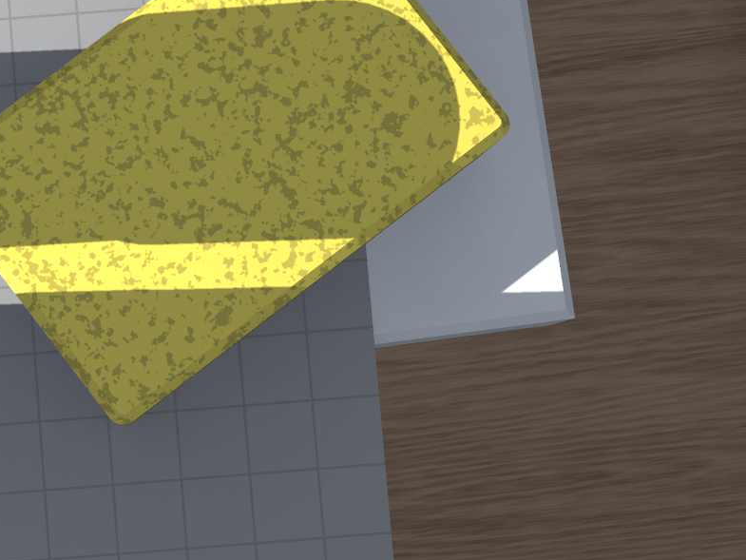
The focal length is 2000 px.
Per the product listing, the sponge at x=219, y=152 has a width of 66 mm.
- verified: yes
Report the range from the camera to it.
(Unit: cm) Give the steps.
True size = 6.6 cm (from the question)
Edges: (121, 22), (317, 279)
Size in the image = √((317 - 121)² + (279 - 22)²) = 323 px
Distance = focal length · true size / size in the image = 2000 · 6.6 / 323 = 40.9 cm
